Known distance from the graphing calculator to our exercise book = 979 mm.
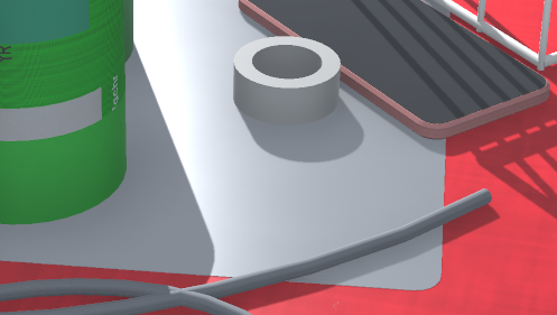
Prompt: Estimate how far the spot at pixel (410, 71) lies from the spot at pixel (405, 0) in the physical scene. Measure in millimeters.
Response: 72 mm

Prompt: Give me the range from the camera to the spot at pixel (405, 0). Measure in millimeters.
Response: 962 mm

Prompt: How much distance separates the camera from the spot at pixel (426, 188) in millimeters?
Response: 830 mm

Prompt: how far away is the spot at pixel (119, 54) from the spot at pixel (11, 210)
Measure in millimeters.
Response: 77 mm

